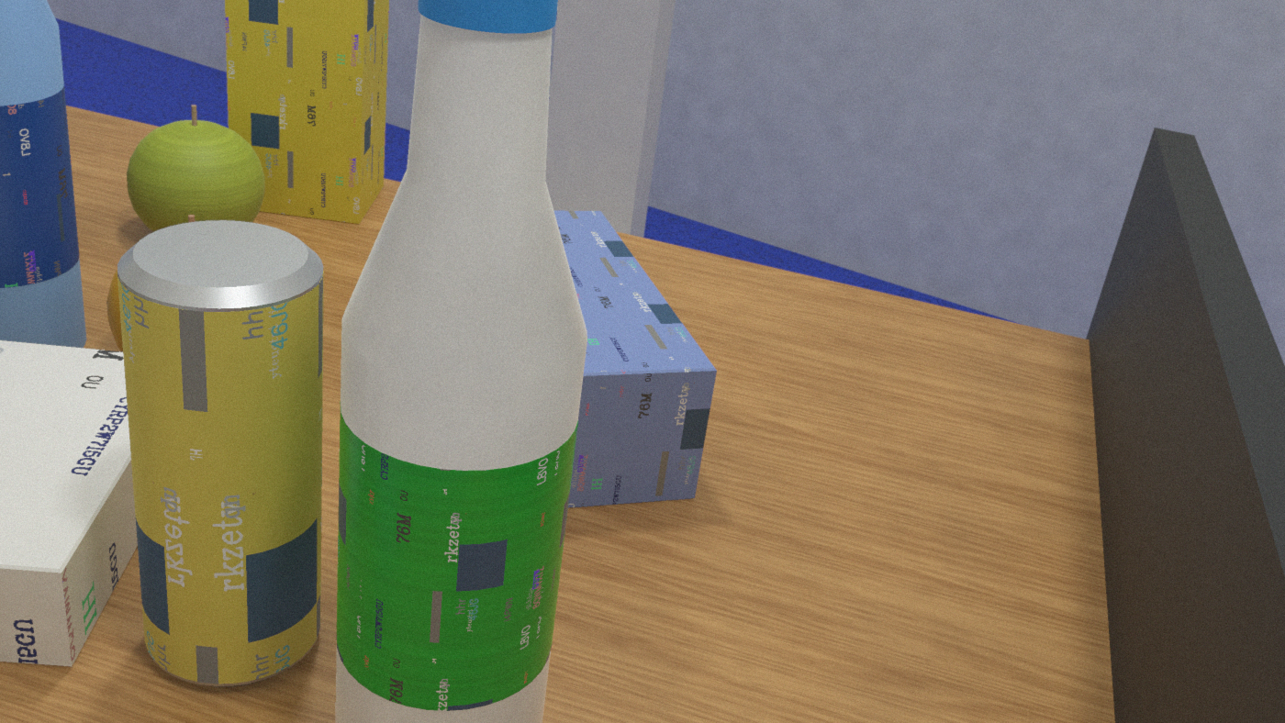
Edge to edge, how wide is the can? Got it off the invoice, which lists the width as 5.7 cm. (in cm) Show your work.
Physical span ≈ 5.7 cm (given)
So the width is 5.7 cm.
